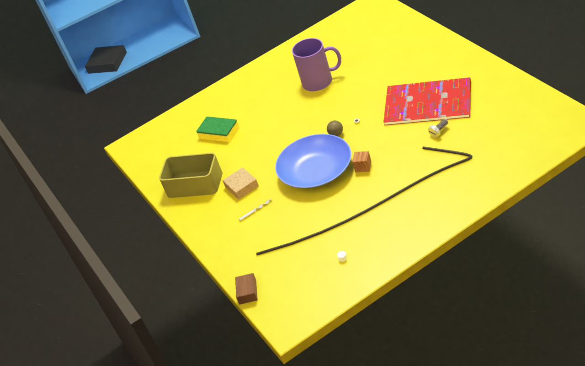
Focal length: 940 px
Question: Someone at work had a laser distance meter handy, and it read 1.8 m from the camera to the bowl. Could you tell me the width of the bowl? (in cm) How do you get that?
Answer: Depth ≈ 180.0 cm (your figure)
Edges: (276, 172), (350, 150)
Size in pixels = √((350 - 276)² + (172 - 150)²) = 77 px
Physical size = depth × size in pixels / focal length = 180.0 × 77 / 940 = 14.7 cm
